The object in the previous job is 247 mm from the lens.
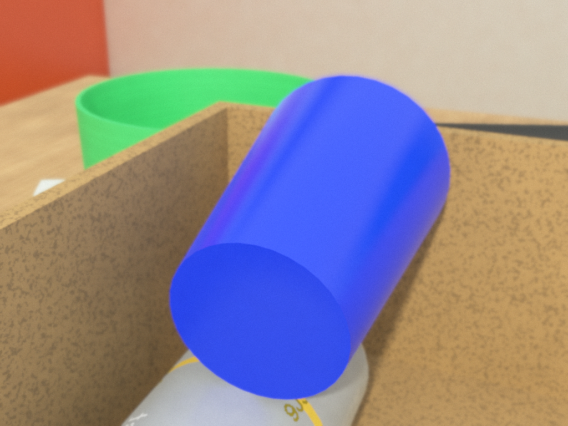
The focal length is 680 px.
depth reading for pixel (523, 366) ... 309 mm
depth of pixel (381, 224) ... 205 mm
